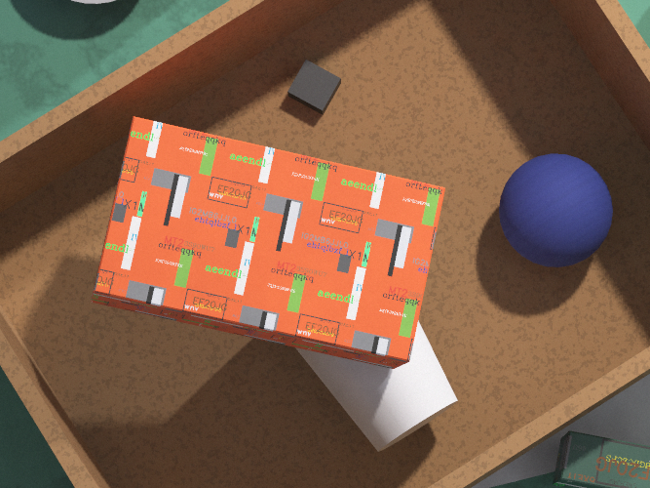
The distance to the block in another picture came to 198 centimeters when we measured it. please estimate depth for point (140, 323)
Close to 155 centimeters.
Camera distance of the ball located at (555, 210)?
I'd say 149 centimeters.
